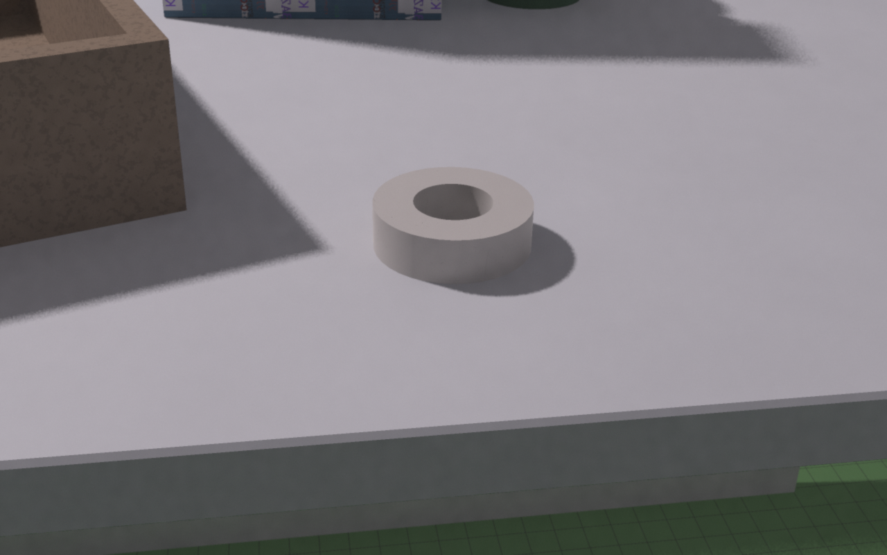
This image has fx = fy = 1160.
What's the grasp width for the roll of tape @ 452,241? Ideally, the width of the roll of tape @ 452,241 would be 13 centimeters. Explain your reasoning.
Distance from the camera ≈ 45.2 cm
Opposite edges: (373, 225), (532, 225)
Apparent span = 532 − 373 = 159 px
Physical span = distance from the camera × apparent span / focal length = 45.2 × 159 / 1160 = 6.2 cm
